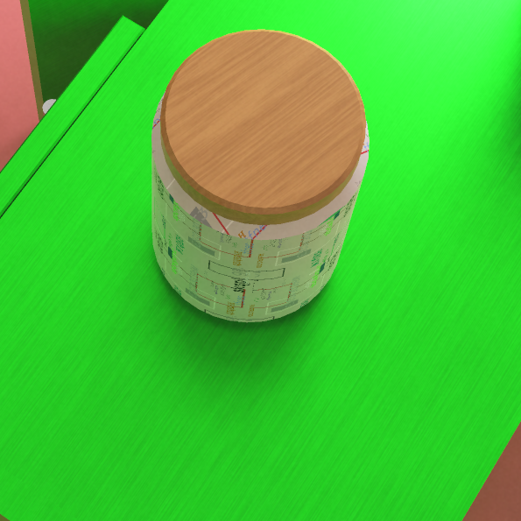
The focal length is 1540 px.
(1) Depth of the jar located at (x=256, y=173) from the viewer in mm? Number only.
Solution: 606
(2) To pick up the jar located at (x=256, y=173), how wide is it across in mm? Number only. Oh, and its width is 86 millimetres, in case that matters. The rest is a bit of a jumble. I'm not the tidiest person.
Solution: 86
